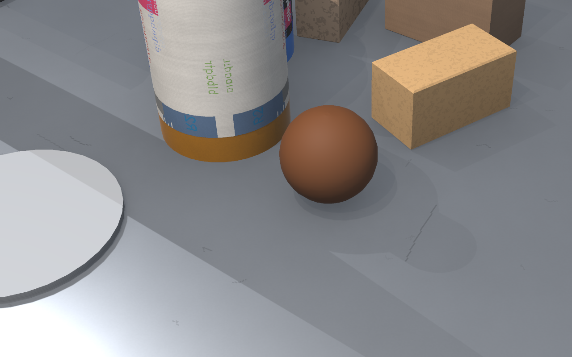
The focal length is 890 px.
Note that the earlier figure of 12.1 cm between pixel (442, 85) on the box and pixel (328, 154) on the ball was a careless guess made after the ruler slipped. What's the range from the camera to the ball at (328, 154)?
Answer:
About 37.4 cm.
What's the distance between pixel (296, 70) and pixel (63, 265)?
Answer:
About 18 cm.
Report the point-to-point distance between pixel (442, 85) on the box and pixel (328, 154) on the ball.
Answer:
About 7.7 cm.
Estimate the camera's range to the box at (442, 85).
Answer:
About 41.6 cm.
